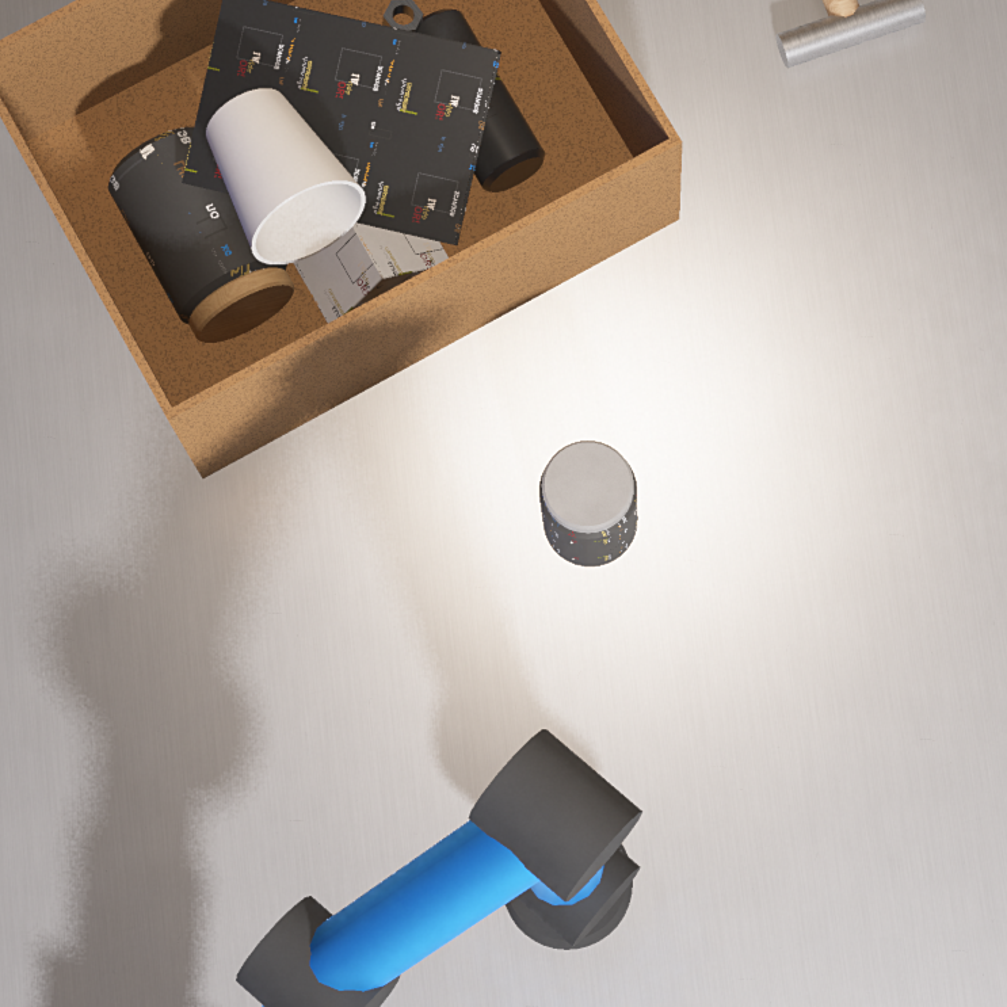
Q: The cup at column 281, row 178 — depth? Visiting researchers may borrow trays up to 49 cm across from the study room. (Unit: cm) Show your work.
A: Physical size ≈ 7.4 cm
Edge pixels: (229, 194), (329, 153)
Size in pixels = sqrt((329 - 229)^2 + (194 - 153)^2) = 108 px
Focal length ≈ 3110 px
Depth = focal length * physical size / size in pixels = 3110 * 7.4 / 108 = 213.1 cm
